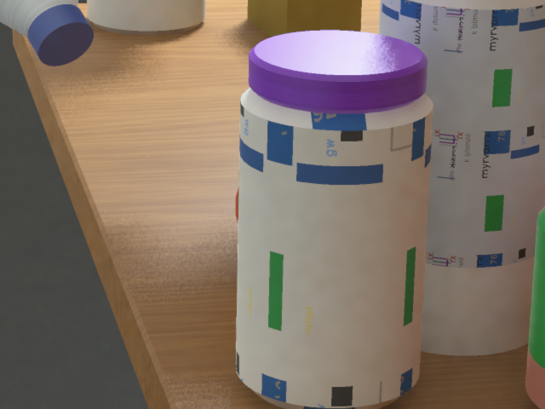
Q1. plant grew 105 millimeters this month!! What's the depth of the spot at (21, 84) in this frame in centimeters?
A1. 397.9 centimeters.

